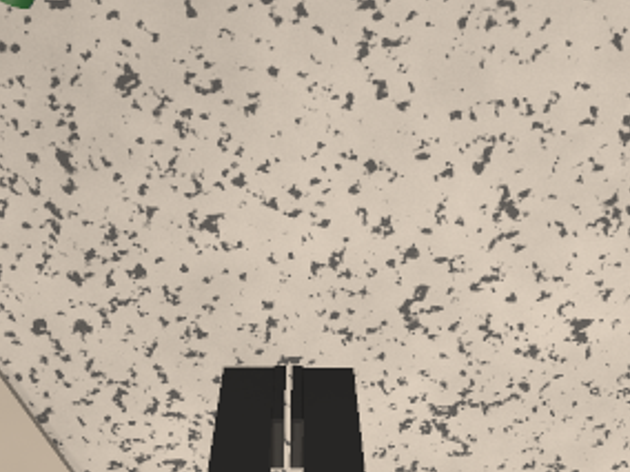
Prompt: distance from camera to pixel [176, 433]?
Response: 272 mm.

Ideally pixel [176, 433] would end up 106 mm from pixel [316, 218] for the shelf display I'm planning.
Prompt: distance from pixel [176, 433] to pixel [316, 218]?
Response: 109 mm.

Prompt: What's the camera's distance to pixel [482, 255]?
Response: 234 mm.

